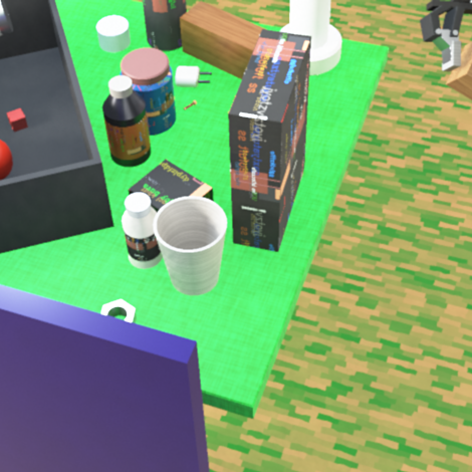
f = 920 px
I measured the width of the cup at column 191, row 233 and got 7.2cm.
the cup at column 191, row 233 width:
7.2cm
